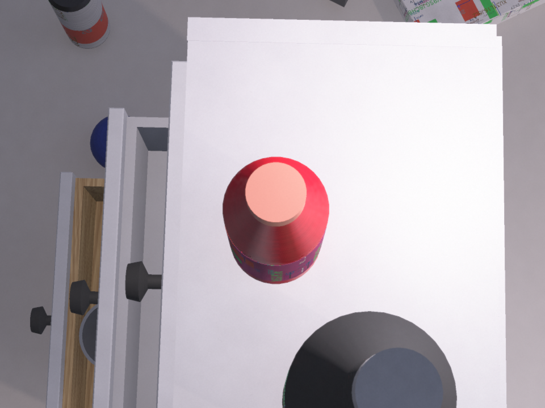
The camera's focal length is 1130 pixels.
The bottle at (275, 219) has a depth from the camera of 55.1 centimeters.
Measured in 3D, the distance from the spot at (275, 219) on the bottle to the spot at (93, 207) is 64.9 centimeters.
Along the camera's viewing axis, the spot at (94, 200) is 117.9 centimeters out.
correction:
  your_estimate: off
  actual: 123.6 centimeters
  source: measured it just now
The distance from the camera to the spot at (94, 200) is 123.6 centimeters.
